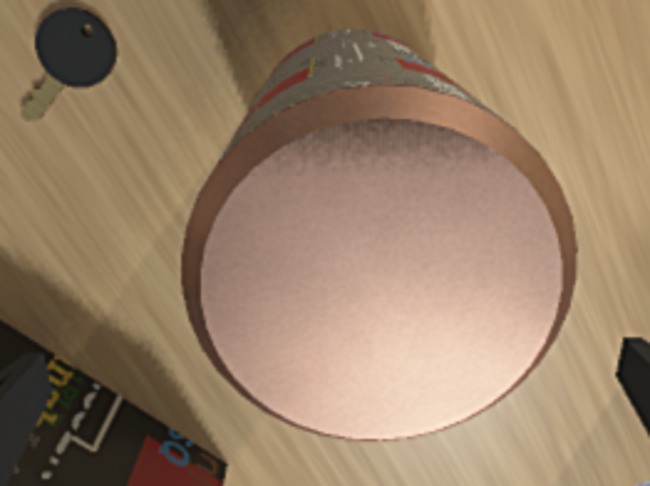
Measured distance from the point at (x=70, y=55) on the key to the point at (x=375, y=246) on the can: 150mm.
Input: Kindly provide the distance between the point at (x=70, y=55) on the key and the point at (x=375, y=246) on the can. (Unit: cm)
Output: 15 centimeters.
